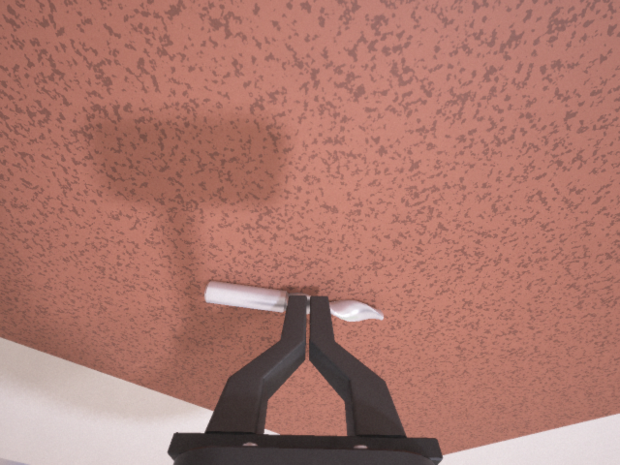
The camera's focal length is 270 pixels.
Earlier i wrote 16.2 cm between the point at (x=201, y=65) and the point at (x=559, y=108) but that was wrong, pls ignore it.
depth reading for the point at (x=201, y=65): 9.3 cm
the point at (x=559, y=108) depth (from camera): 9.6 cm
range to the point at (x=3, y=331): 19.6 cm
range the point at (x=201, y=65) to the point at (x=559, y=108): 12.7 cm
